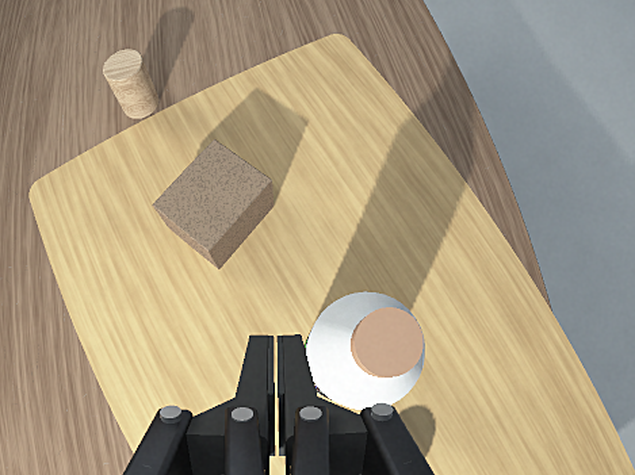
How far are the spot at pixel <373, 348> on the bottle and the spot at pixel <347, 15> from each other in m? 0.407 m
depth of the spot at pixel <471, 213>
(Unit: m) 0.392 m
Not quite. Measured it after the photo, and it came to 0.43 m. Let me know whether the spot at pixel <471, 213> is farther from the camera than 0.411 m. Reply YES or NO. YES
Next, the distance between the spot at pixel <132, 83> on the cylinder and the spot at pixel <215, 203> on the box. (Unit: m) 0.159 m
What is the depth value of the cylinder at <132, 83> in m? 0.386 m
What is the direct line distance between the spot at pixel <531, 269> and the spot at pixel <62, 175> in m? 0.496 m
